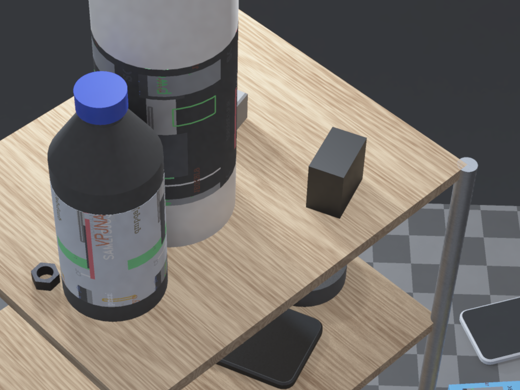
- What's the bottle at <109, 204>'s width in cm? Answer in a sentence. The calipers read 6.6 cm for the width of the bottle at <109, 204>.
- The width of the bottle at <109, 204> is 6.6 centimeters.
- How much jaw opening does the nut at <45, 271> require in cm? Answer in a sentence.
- For the nut at <45, 271>, the width is 1.7 centimeters.
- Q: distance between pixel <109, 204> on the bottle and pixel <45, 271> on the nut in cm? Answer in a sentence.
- As the crow flies, pixel <109, 204> on the bottle to pixel <45, 271> on the nut is 12.1 centimeters.
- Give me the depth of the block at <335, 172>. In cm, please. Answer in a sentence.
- The distance between the lens and the block at <335, 172> is 95.5 centimeters.
